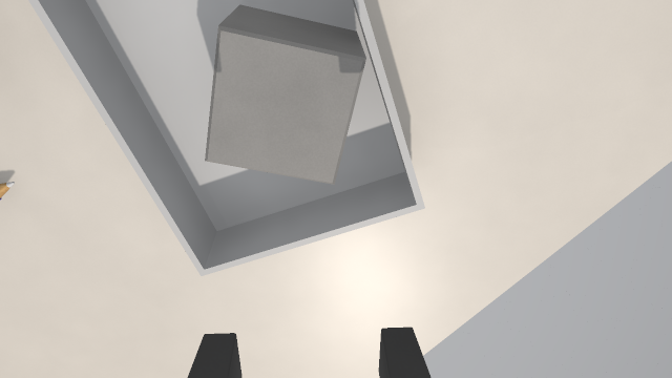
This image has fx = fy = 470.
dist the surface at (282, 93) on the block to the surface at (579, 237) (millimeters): 1507
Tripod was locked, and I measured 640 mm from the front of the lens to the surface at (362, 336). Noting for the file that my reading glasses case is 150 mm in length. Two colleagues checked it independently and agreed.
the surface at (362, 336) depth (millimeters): 640
